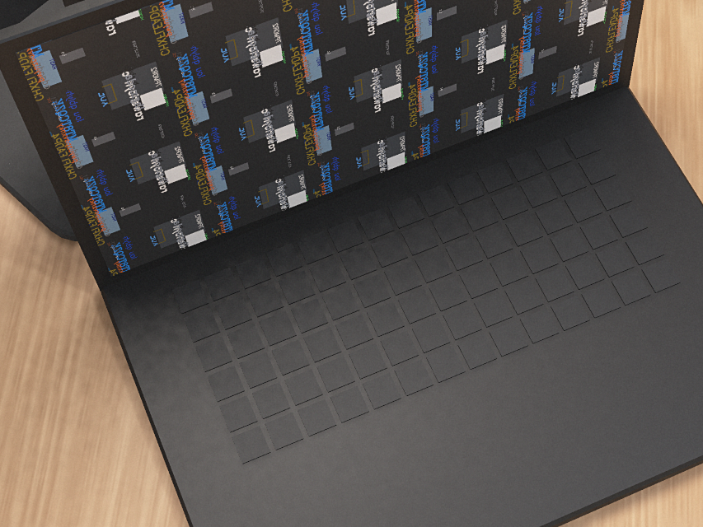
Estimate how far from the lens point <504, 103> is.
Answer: Approx. 75 cm
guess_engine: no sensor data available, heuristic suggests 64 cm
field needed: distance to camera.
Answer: Approx. 75 cm
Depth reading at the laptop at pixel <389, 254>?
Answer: Approx. 74 cm
